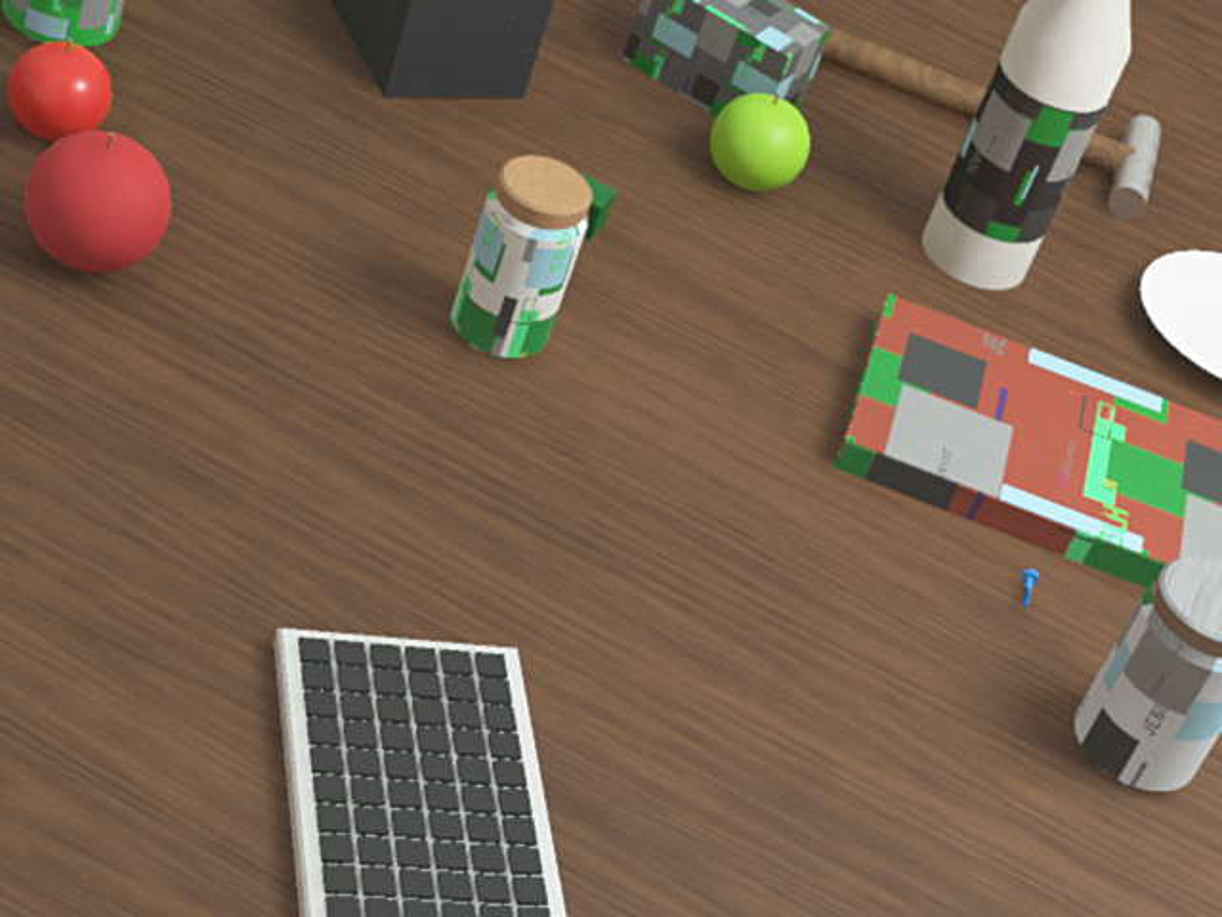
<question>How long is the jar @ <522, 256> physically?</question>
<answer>about 0.12 meters</answer>
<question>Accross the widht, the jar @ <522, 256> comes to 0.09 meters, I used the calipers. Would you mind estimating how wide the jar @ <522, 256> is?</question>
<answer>0.09 meters</answer>
